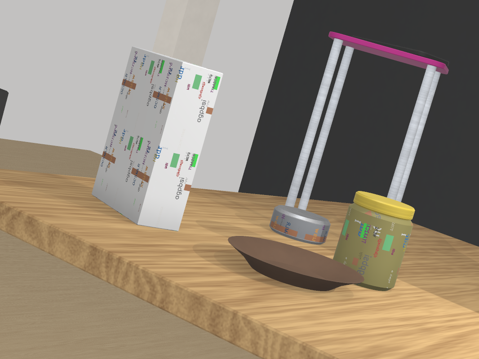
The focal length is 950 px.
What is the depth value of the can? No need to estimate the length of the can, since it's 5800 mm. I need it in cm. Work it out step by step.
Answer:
5800 mm can't be right, so I'll go by the picture.
Actual span: about 8.3 cm
Edges: (272, 216), (327, 233)
Apparent span = sqrt((327 - 272)^2 + (233 - 216)^2) = 58 px
Depth = focal length * actual span / apparent span = 950 * 8.3 / 58 = 135.9 cm
